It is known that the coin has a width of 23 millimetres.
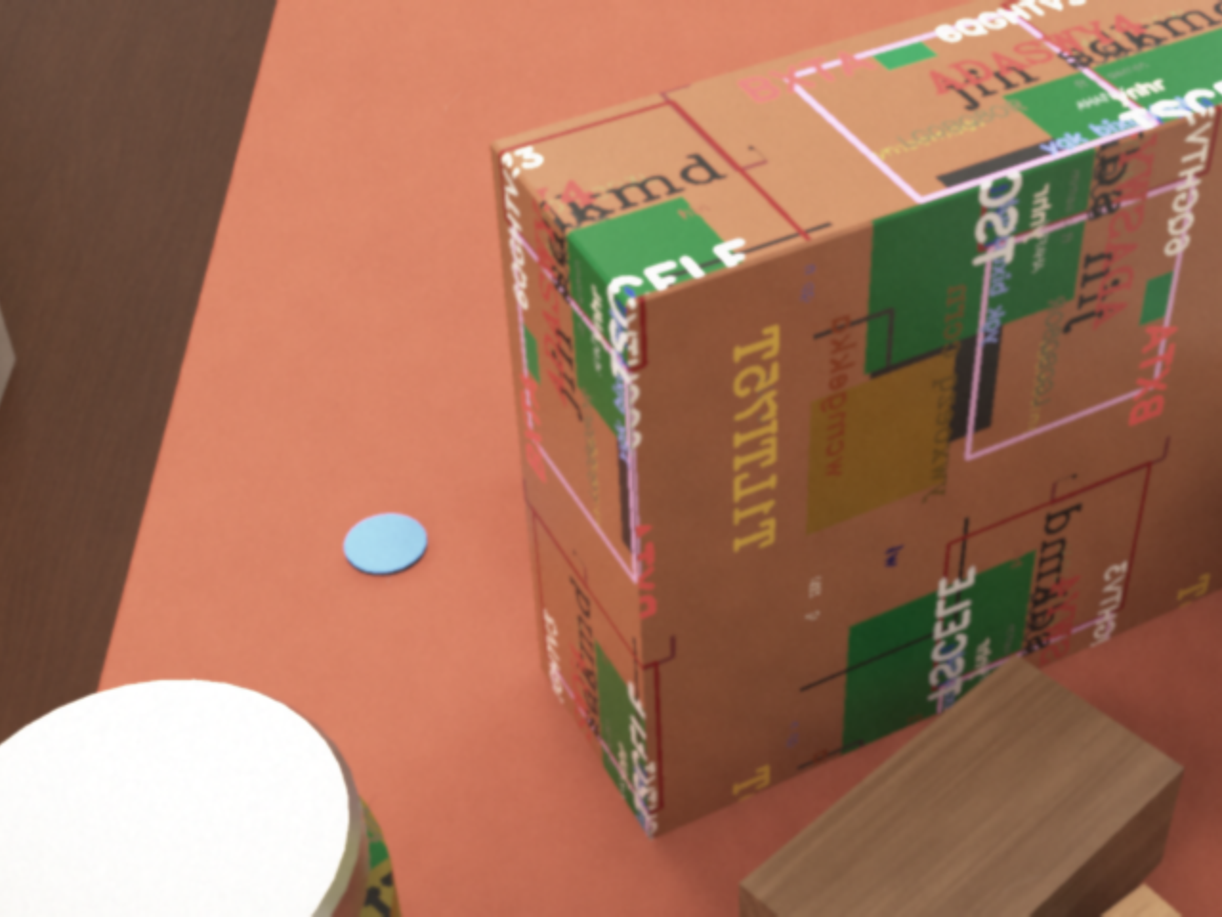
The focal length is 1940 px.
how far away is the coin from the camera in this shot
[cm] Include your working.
True span = 2.3 cm (given)
Endpoints: (344, 545), (426, 545)
Apparent span = 426 - 344 = 82 px
Depth = focal length × true span / apparent span = 1940 × 2.3 / 82 = 54.4 cm
